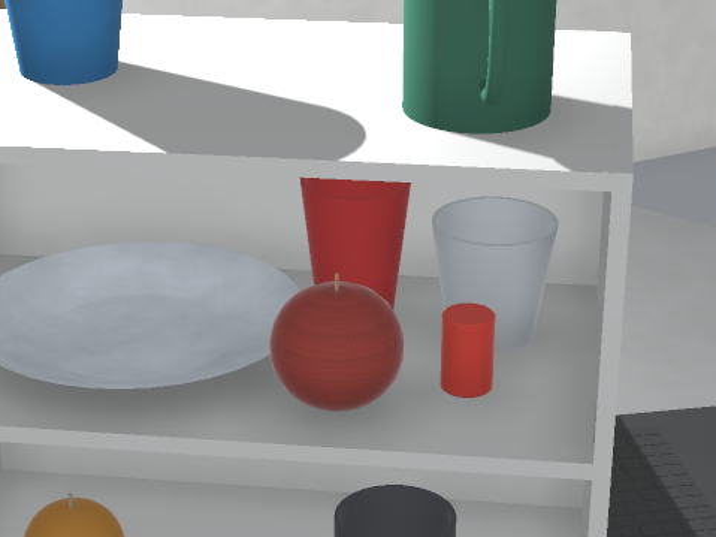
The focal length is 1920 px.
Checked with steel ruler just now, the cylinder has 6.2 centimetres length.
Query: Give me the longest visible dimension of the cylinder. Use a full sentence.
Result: Along its longest axis, the cylinder measures 6.2 centimetres.
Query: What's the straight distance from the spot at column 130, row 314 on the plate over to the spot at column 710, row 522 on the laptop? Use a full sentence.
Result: Going straight from the spot at column 130, row 314 on the plate to the spot at column 710, row 522 on the laptop covers 73.5 centimetres.
